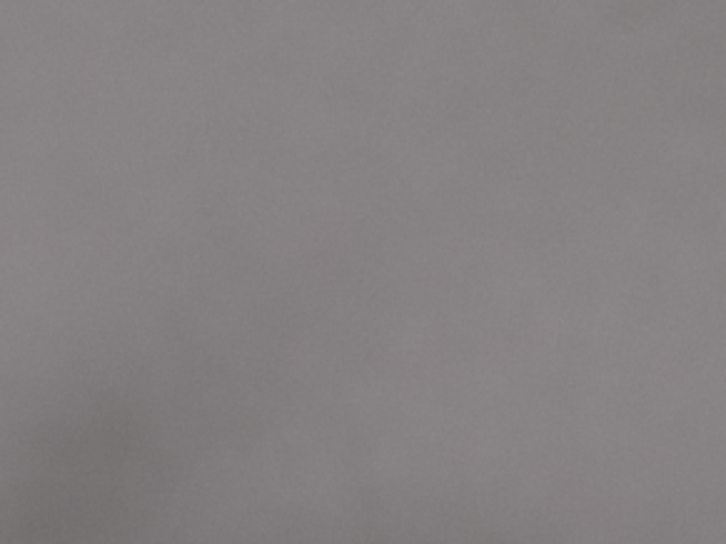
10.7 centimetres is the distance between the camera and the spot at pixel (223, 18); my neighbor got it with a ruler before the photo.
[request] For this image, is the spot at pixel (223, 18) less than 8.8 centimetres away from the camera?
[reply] no
